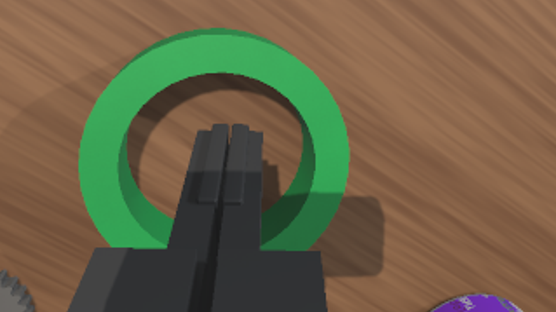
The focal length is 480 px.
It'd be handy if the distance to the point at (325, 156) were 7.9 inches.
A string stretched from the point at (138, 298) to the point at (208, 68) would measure 4.3 inches.
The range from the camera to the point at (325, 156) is 7.6 inches.
